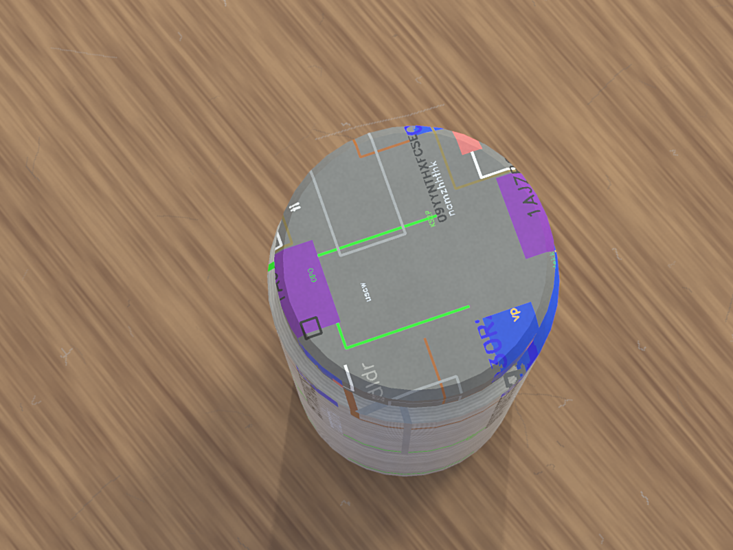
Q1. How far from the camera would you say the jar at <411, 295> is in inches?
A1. ~14.4 in.

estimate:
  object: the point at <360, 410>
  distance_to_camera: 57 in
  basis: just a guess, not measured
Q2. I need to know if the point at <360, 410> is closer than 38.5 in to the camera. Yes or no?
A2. Yes.

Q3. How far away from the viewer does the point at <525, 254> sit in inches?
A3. ~14.5 in.

